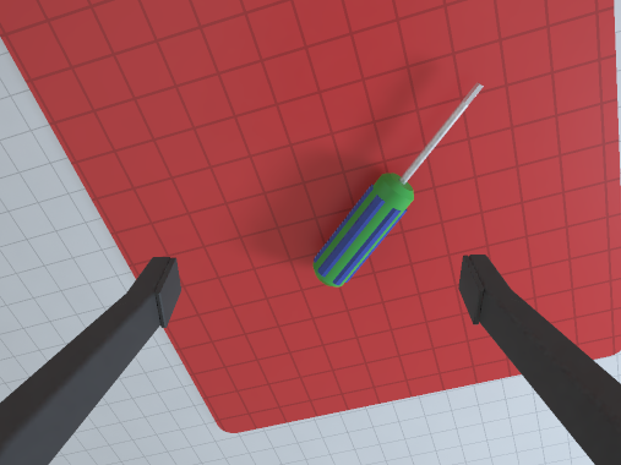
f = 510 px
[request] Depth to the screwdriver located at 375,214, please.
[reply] around 24.3 cm
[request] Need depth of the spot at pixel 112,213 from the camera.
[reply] around 27 cm
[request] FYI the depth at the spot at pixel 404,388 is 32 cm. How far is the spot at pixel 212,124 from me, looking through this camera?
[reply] around 24.1 cm
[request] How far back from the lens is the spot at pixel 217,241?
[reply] around 27.3 cm
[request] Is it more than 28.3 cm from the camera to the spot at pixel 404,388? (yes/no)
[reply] yes
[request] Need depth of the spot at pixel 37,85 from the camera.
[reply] around 23.5 cm
